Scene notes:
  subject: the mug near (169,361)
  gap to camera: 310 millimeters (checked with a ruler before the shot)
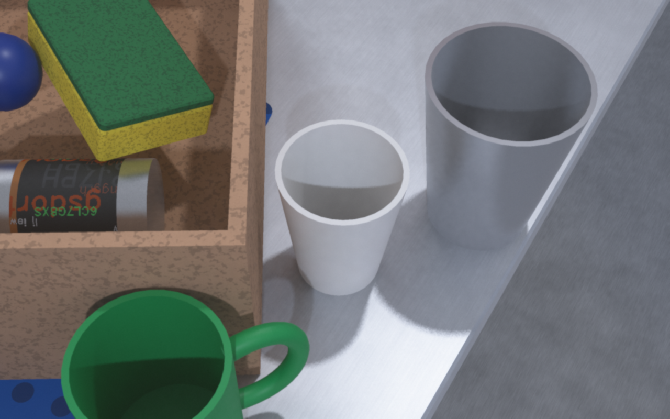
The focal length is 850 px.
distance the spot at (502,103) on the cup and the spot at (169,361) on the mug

173 millimeters

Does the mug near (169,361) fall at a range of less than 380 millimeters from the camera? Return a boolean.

True

